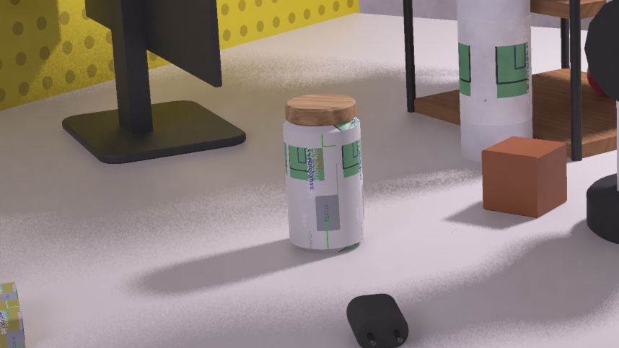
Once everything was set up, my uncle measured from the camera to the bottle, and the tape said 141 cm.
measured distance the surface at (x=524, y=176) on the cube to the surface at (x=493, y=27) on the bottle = 21 cm
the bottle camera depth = 141 cm
